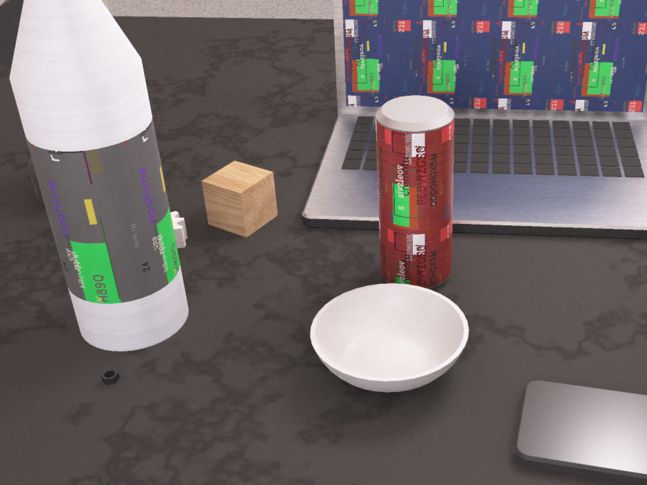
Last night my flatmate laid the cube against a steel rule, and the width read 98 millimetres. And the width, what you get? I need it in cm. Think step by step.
True span ≈ 9.8 cm (your figure)
So the width is 9.8 cm.
